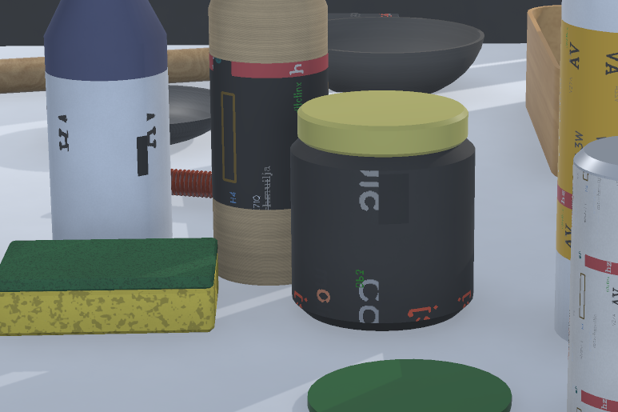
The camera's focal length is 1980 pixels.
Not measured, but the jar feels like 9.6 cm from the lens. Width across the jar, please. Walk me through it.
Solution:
Depth ≈ 94.5 cm
Edges: (291, 210), (474, 210)
Apparent size = 474 - 291 = 183 px
True size = depth × apparent size / focal length = 94.5 × 183 / 1980 = 8.7 cm
